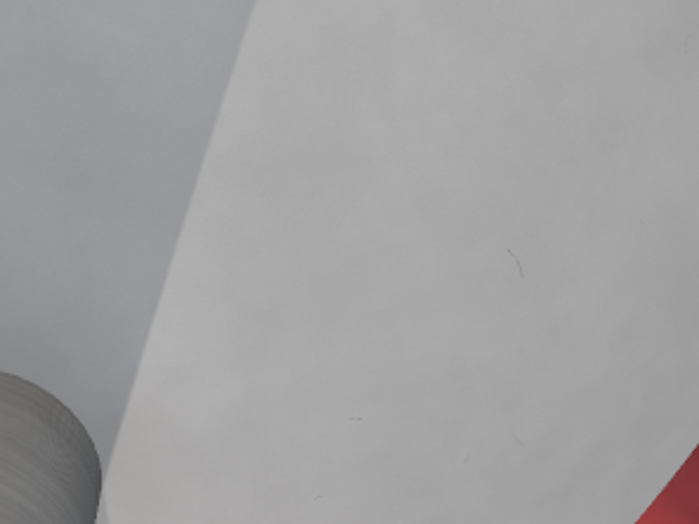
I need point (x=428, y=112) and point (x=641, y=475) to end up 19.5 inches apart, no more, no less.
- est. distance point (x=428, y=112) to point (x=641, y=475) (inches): 7.8
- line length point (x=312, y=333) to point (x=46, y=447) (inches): 4
